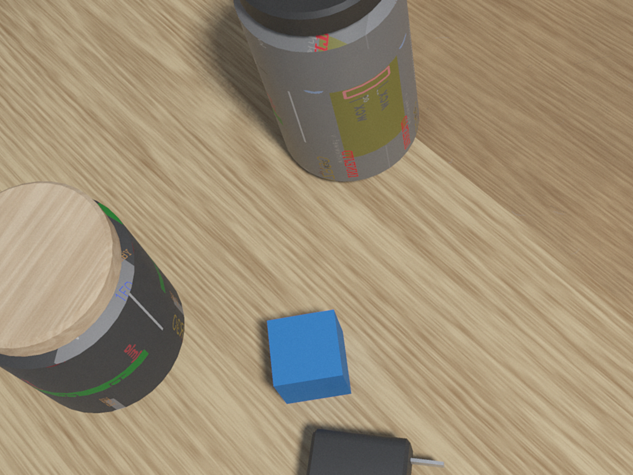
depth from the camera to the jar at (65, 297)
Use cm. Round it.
38
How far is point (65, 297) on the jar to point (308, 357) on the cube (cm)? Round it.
11
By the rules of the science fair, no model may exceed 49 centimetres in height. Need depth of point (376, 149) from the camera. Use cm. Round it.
47
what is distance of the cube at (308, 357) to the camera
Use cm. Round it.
43
